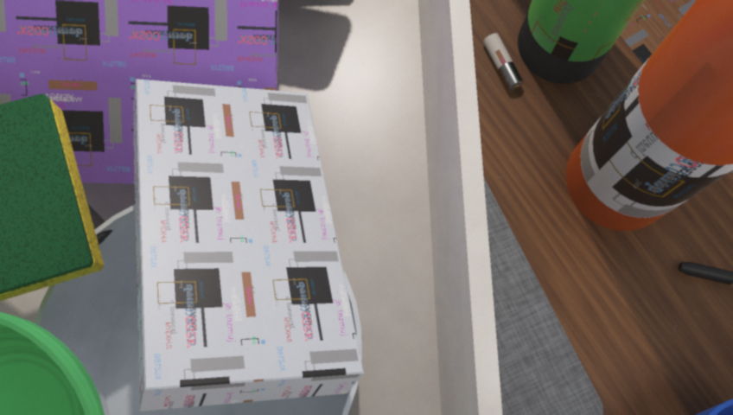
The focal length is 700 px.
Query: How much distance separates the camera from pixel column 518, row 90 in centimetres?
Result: approx. 60.2 cm
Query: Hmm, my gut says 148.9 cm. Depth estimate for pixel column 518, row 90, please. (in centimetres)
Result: approx. 60.2 cm
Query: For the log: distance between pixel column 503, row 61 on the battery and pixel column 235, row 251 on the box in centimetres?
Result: approx. 32.2 cm
